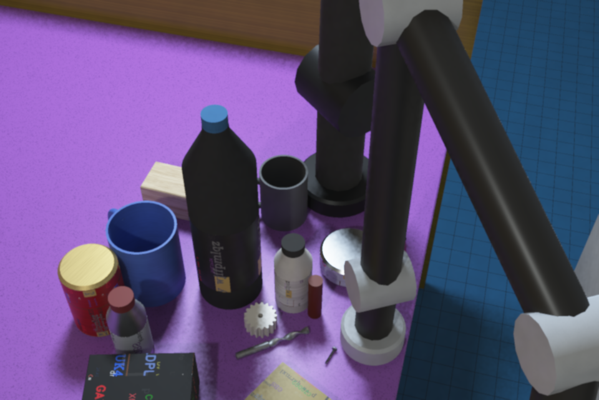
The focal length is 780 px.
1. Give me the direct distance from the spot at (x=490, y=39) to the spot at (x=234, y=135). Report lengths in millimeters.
approx. 1820 millimetres
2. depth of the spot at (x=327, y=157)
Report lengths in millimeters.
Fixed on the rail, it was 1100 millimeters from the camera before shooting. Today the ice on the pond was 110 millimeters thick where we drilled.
1100 millimetres
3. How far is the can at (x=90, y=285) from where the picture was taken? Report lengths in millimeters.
approx. 934 millimetres
